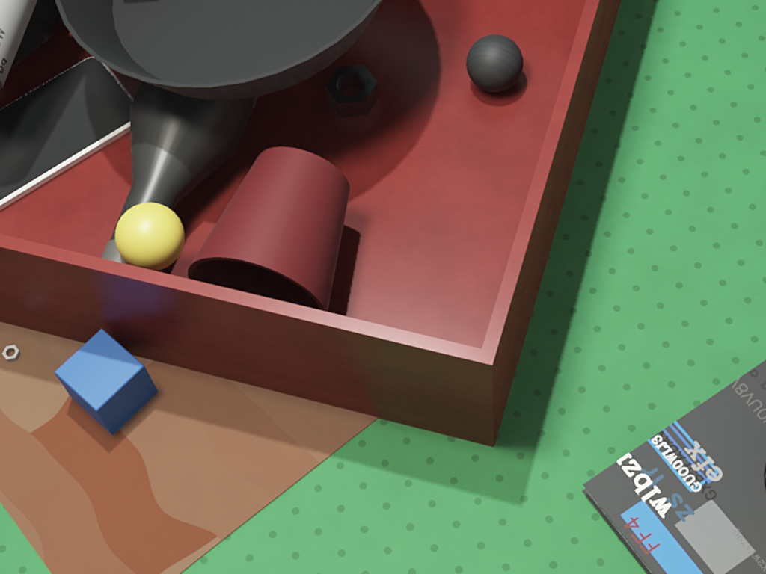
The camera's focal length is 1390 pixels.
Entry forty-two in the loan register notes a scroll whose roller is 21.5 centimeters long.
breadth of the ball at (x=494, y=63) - 3.9 centimeters
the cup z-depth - 84 centimeters
